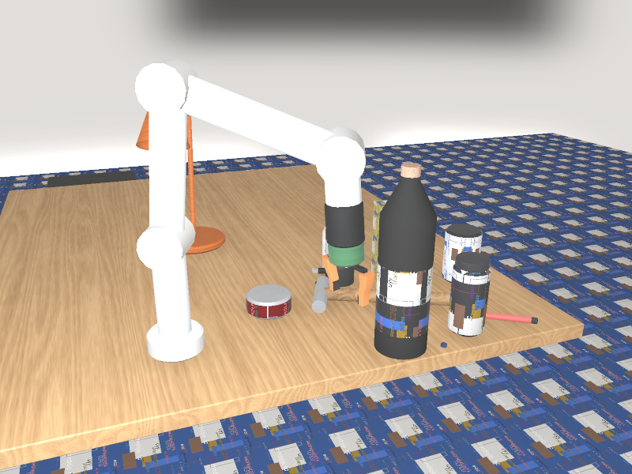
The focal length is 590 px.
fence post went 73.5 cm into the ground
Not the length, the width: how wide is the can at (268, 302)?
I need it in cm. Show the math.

Depth ≈ 108.5 cm
Endpoints: (246, 302), (291, 302)
Apparent size = 291 - 246 = 45 px
Real size = depth × apparent size / focal length = 108.5 × 45 / 590 = 8.3 cm
